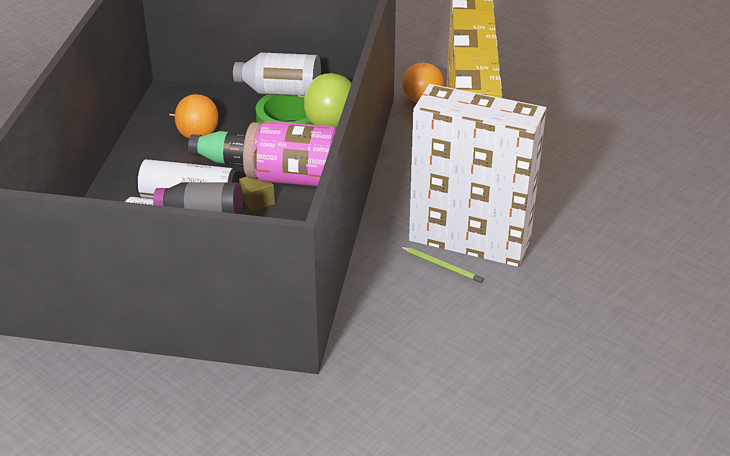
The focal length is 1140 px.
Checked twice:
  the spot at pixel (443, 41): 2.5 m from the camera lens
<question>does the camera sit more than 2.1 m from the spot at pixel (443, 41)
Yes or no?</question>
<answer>yes</answer>
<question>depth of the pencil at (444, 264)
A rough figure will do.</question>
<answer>1.9 m</answer>
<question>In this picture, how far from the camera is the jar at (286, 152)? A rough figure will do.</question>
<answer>1.9 m</answer>
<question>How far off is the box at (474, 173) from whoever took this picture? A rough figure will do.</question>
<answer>1.8 m</answer>
